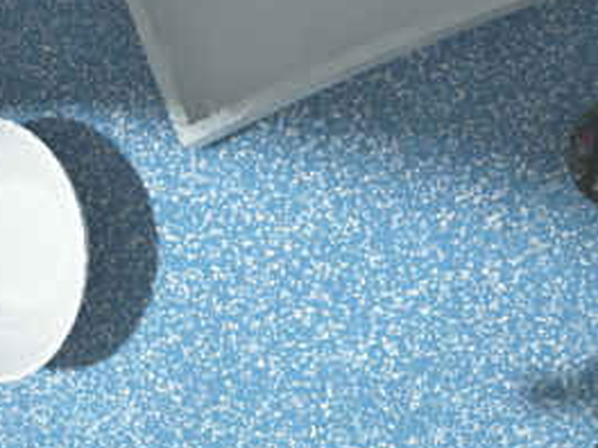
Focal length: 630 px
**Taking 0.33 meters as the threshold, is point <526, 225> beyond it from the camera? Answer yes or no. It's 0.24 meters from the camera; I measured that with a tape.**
no

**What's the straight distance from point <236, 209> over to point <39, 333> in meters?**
0.106 meters

